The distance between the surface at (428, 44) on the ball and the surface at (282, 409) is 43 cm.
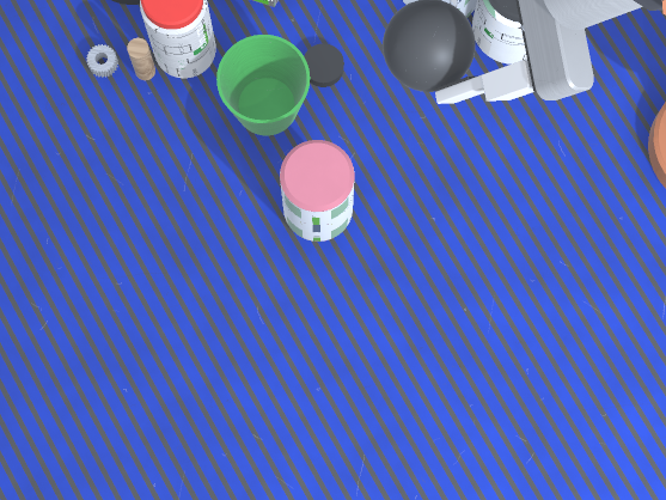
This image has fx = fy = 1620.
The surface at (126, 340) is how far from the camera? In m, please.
1.53
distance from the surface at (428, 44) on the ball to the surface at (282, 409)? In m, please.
0.43
